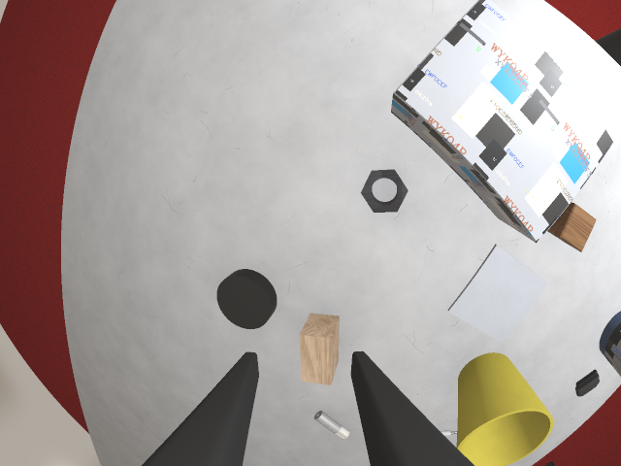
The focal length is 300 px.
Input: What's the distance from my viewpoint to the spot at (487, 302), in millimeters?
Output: 231 millimeters
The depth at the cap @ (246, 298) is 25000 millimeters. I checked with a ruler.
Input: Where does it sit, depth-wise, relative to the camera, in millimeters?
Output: 25000 millimeters can't be right. It looks like about 274 millimeters.
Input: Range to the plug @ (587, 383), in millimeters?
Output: 211 millimeters
